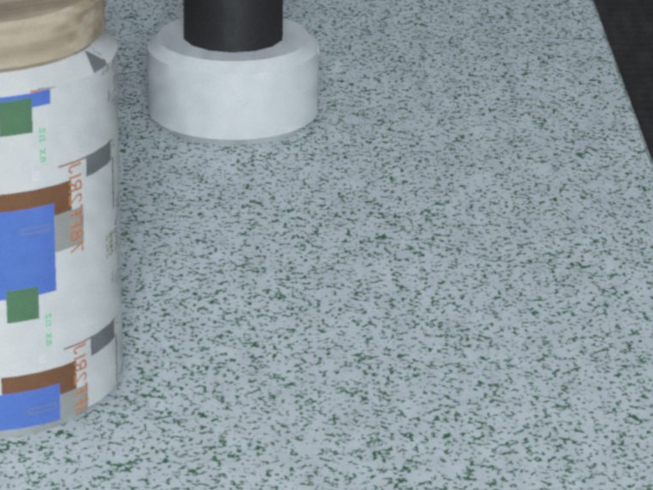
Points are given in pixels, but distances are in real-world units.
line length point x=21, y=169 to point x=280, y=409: 11.9 centimetres
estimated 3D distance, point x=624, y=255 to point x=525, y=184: 7.1 centimetres
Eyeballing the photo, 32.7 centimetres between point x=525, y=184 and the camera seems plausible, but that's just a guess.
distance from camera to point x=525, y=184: 88.8 centimetres
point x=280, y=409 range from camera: 71.8 centimetres
